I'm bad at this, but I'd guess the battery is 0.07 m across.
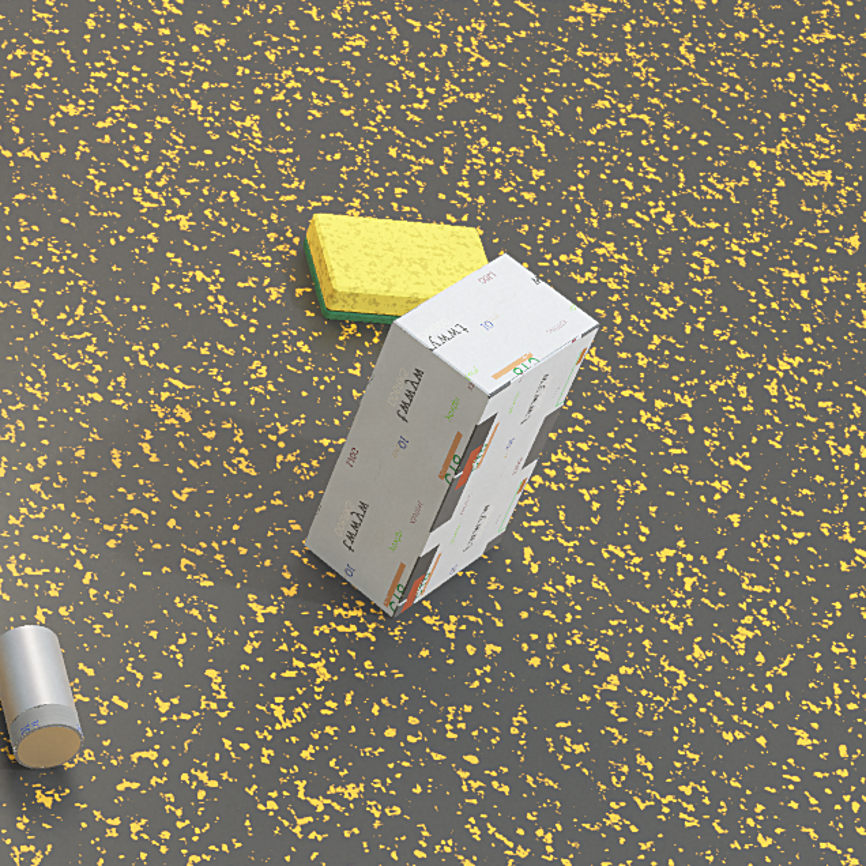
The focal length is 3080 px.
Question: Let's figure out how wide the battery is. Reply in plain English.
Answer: 0.03 m, roughly.

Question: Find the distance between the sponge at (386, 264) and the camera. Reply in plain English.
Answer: About 1.74 m.

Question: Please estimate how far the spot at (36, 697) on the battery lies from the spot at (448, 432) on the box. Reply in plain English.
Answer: About 0.24 m apart.

